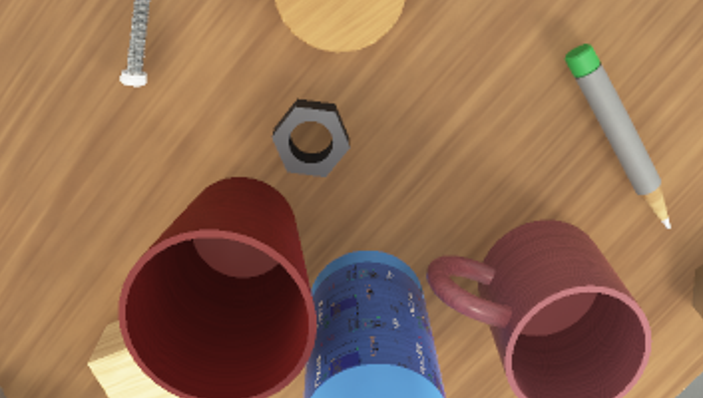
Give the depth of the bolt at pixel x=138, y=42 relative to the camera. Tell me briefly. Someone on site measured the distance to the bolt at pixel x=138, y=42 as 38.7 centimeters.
Using the given value, 38.7 centimeters.

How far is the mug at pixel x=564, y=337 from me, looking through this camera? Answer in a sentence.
It's 44 centimeters away.

